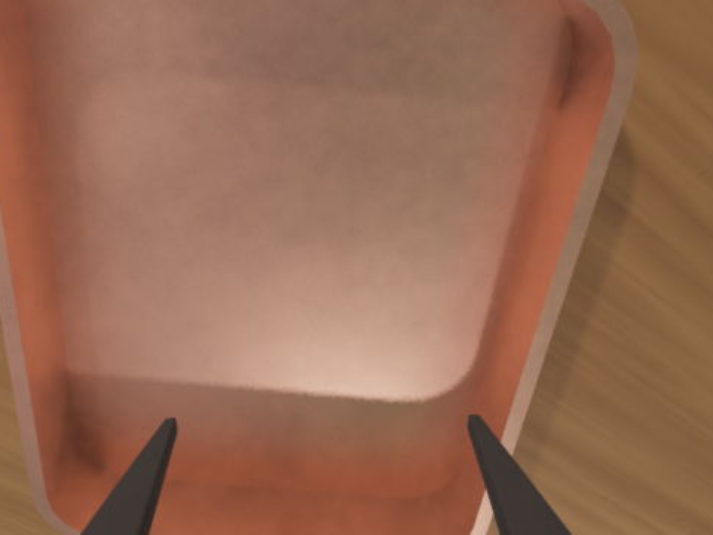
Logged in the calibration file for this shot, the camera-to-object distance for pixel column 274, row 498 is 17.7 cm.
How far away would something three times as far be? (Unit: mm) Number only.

531

